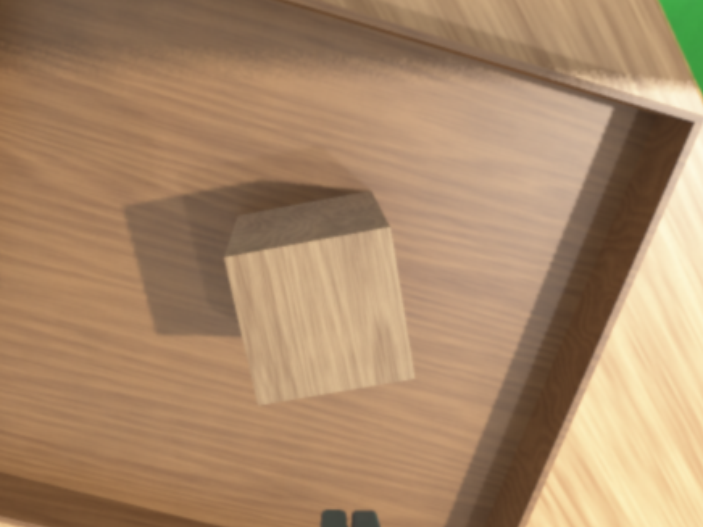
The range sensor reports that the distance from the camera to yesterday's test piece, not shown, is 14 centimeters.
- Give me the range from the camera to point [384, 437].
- approximately 27.7 centimeters
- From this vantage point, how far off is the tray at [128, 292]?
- approximately 24.9 centimeters
